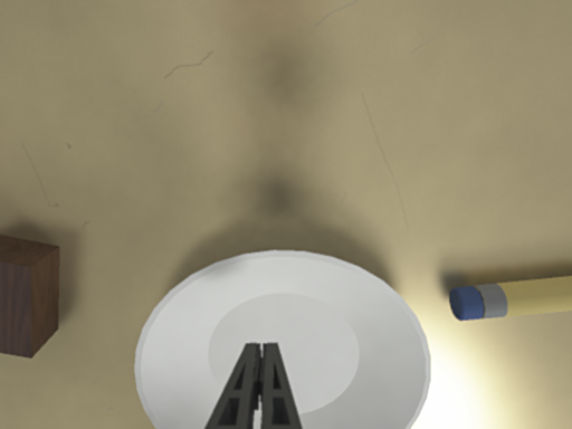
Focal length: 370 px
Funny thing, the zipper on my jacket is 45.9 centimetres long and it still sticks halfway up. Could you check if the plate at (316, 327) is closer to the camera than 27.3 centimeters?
yes

